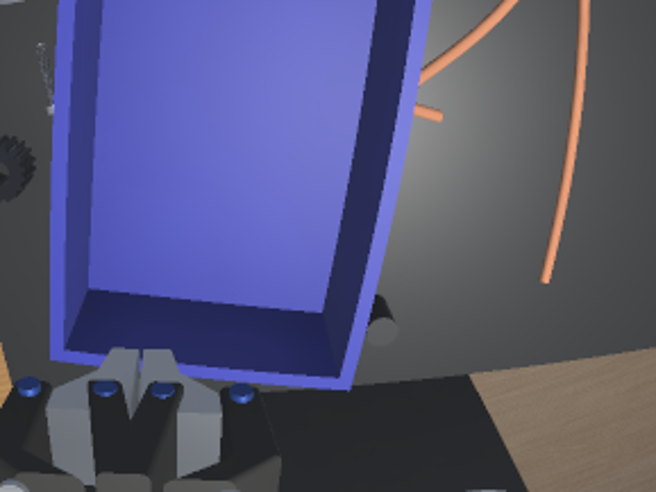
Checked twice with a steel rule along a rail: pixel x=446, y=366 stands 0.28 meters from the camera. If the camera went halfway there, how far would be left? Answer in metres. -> That comes to 0.14 m.
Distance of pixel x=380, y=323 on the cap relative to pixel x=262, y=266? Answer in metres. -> 0.049 m
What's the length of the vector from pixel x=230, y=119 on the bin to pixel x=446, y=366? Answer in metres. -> 0.142 m
